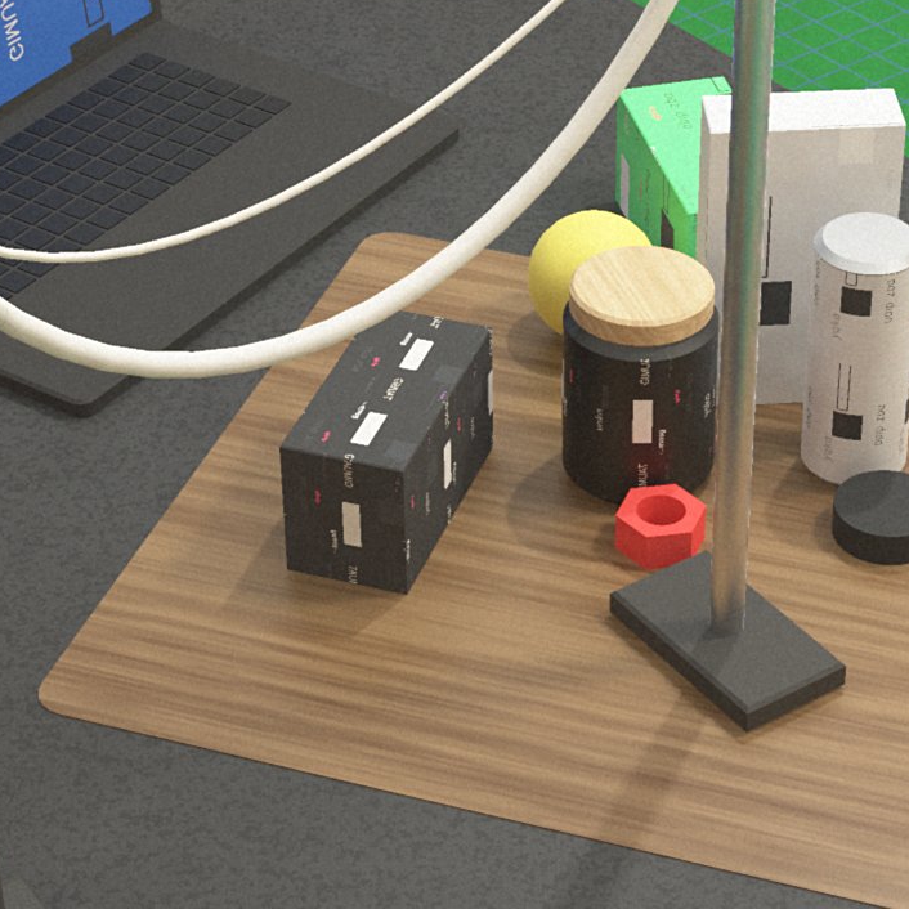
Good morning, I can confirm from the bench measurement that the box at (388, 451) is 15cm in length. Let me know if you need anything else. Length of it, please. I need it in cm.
15
